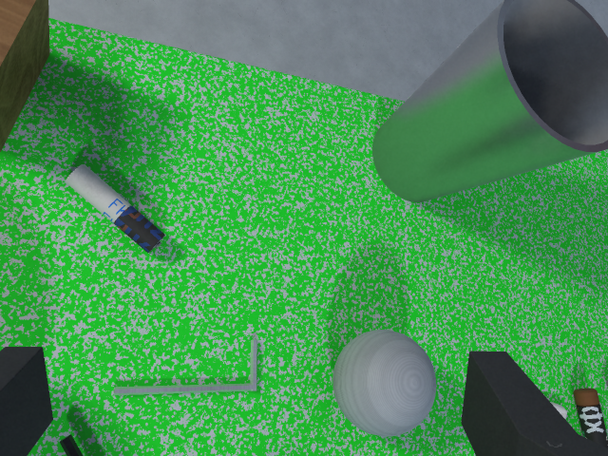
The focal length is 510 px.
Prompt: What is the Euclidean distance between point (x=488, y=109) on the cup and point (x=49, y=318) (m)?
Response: 0.189 meters

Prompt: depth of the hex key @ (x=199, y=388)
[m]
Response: 0.213 meters

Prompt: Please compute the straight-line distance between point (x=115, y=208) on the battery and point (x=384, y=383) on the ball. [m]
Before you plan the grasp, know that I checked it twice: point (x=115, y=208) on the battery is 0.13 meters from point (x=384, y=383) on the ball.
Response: 0.13 meters

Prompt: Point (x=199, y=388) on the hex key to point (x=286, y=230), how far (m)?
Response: 0.083 meters

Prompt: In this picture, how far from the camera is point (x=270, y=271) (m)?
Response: 0.243 meters

